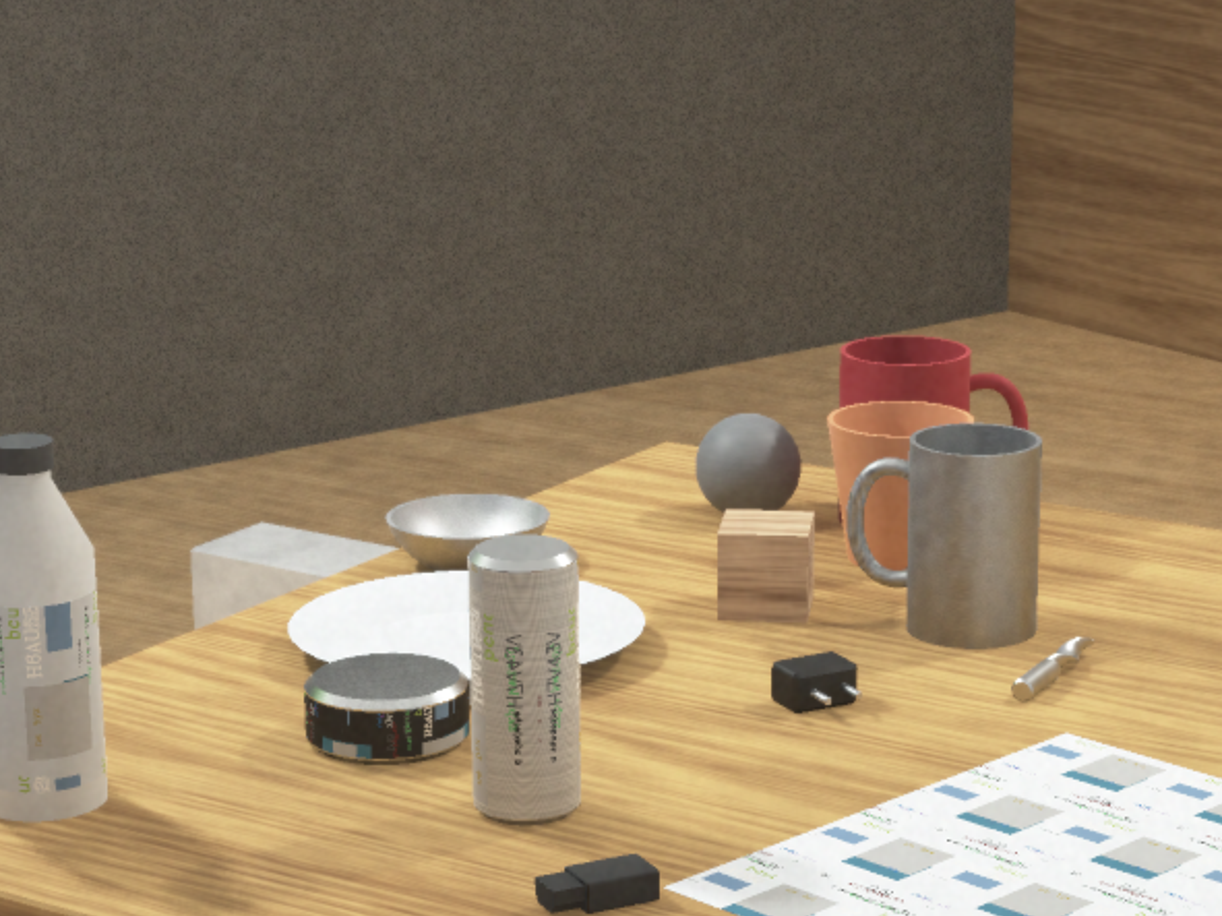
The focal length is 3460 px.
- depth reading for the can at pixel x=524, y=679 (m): 1.65
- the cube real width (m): 0.05
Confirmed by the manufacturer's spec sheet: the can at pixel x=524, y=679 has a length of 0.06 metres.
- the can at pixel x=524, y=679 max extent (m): 0.06
